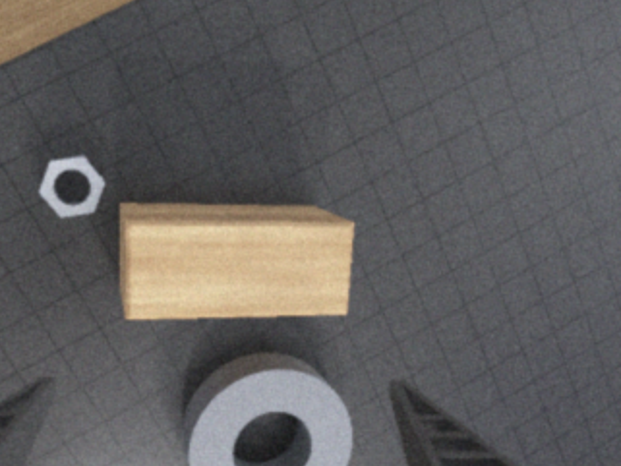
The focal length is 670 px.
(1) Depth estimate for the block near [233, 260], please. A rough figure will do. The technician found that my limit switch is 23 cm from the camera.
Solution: 21 cm
